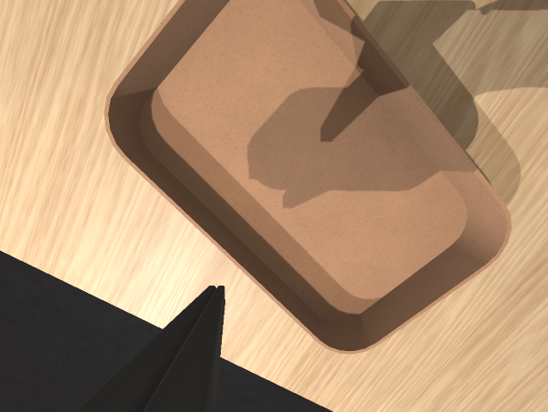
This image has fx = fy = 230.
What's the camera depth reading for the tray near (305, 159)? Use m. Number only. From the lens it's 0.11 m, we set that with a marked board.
0.11
